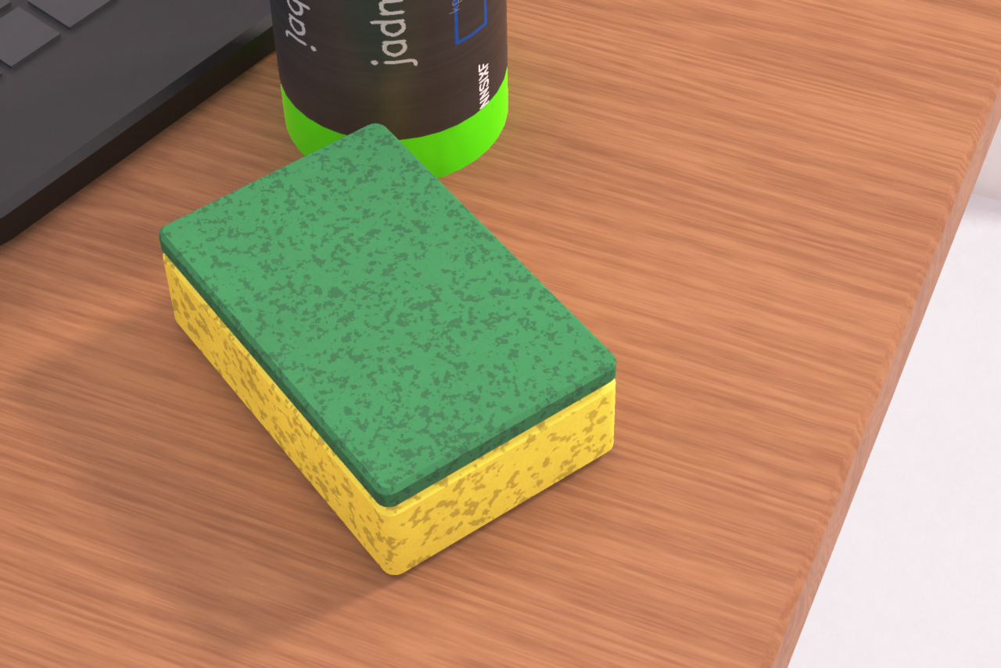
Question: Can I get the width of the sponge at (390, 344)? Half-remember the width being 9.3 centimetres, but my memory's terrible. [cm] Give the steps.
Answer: Depth ≈ 45.8 cm
Edge pixels: (271, 434), (501, 242)
Apparent span = √((501 − 271)² + (434 − 242)²) = 300 px
Focal length ≈ 2140 px
True span = depth × apparent span ÷ focal length = 45.8 × 300 ÷ 2140 = 6.4 cm
